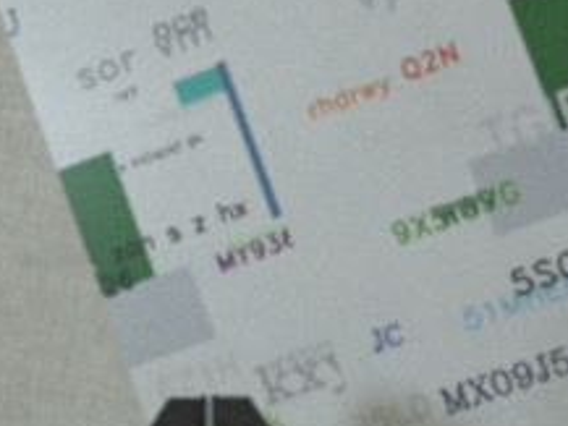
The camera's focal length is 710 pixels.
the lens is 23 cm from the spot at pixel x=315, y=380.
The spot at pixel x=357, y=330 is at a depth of 23 cm.
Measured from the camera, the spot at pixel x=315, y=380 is 23 cm away.
